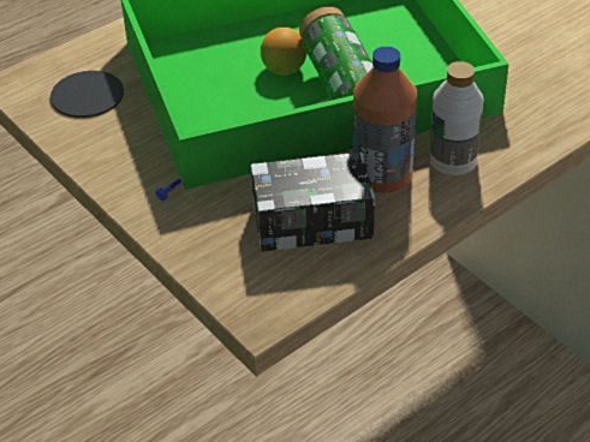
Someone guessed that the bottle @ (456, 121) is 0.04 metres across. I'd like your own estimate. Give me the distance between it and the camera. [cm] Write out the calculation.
Physical size ≈ 5.3 cm
Opposite edges: (432, 116), (480, 120)
Size in the image = √((480 − 432)² + (120 − 116)²) = 48 px
Focal length ≈ 1200 px
Depth = focal length × physical size ÷ size in the image = 1200 × 5.3 ÷ 48 = 132.5 cm
